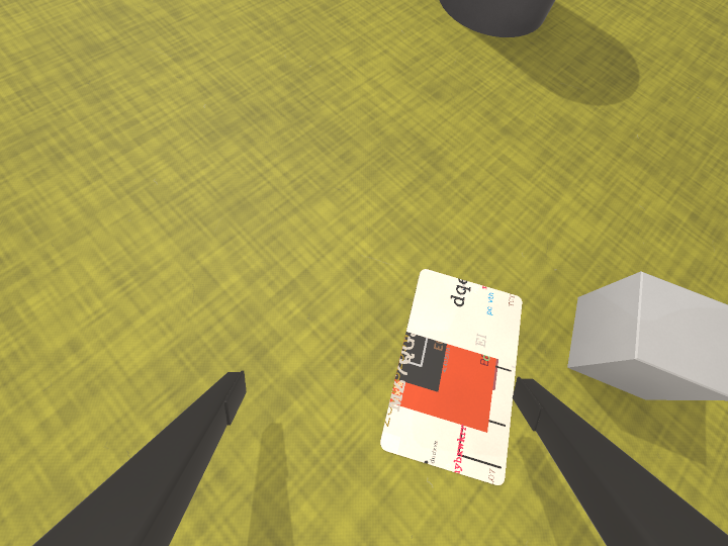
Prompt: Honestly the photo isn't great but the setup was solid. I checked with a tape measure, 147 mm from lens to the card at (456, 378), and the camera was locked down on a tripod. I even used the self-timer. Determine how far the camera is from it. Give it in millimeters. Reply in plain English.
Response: The card at (456, 378) has a depth from the camera of 147 mm.

